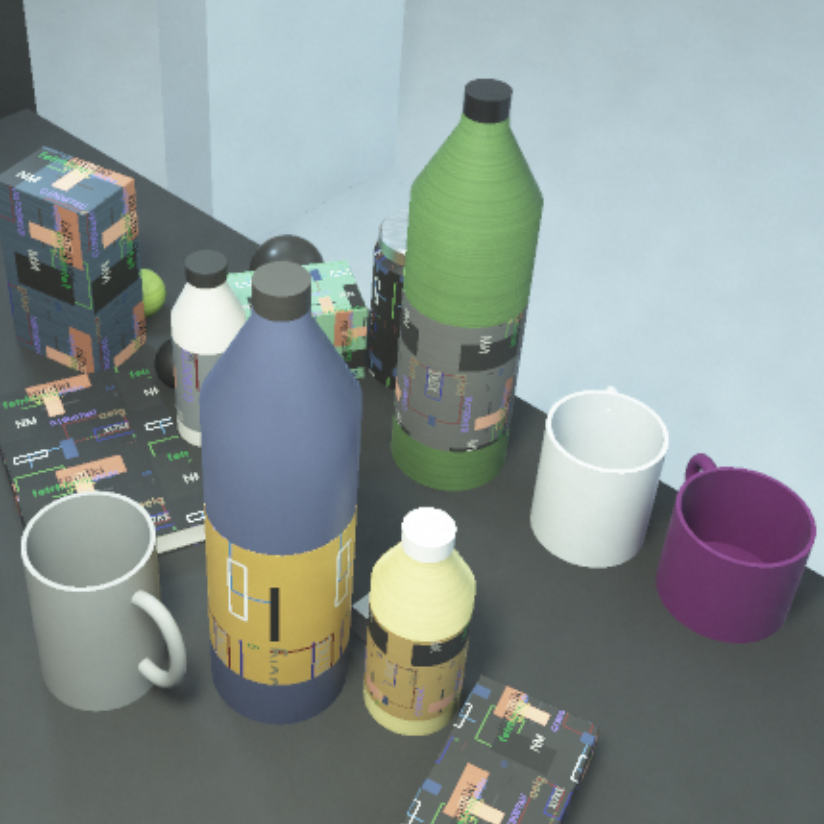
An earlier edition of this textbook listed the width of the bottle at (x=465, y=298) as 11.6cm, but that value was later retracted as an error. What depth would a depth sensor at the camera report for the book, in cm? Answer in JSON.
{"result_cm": 96.7}
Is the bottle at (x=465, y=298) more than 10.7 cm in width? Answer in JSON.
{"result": false}
